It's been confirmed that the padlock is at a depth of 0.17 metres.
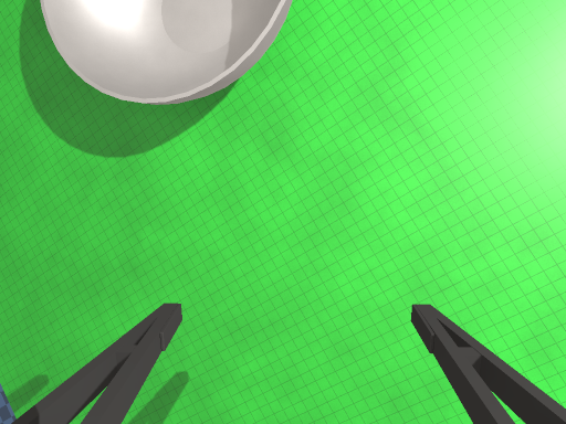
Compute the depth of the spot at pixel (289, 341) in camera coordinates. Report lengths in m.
about 0.308 metres
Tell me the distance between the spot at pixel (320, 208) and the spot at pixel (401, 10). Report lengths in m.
about 0.158 metres
